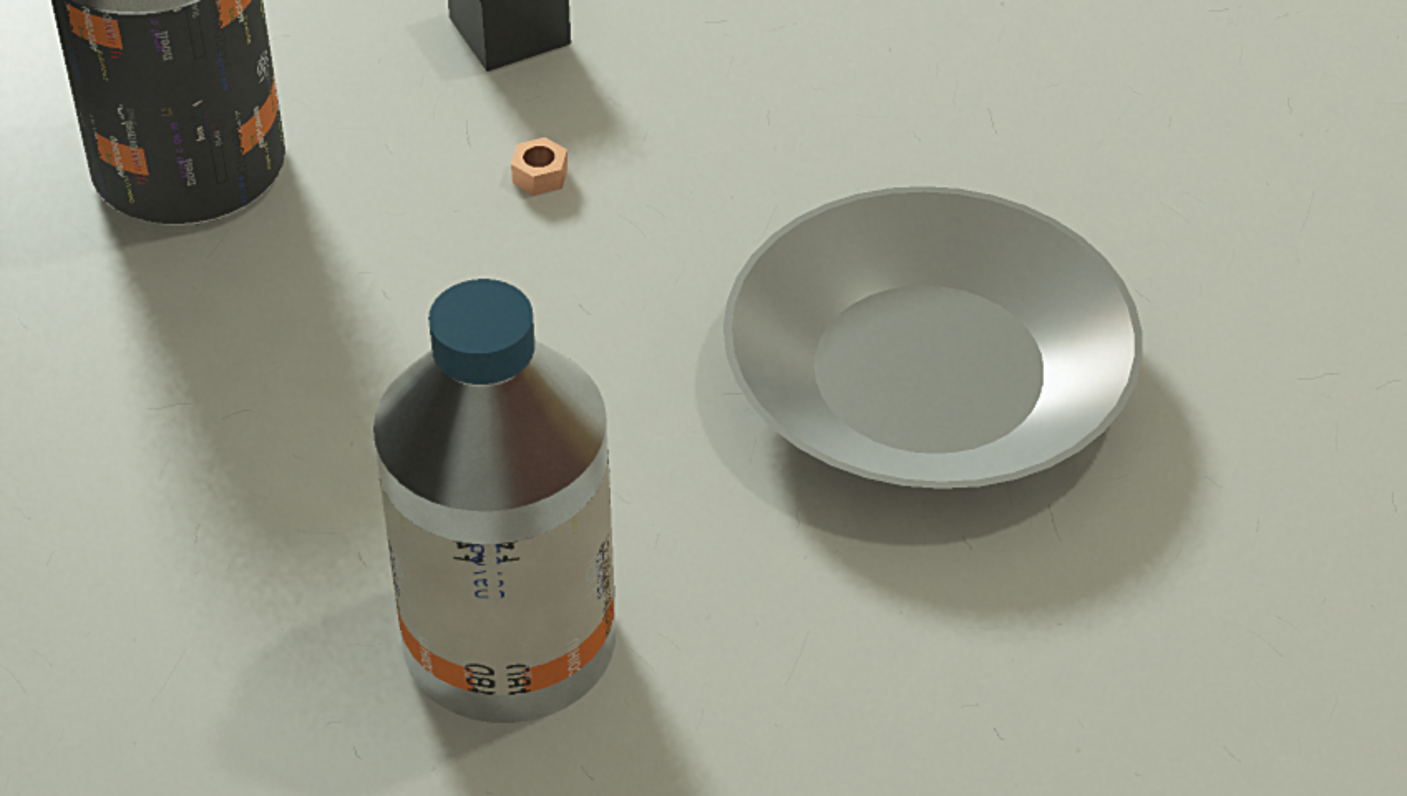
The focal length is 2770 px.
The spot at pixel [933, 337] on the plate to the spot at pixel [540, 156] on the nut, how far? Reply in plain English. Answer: Roughly 17.3 centimetres in a straight line.
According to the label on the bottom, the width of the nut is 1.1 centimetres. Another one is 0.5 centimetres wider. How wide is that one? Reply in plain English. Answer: It works out to 1.6 centimetres.
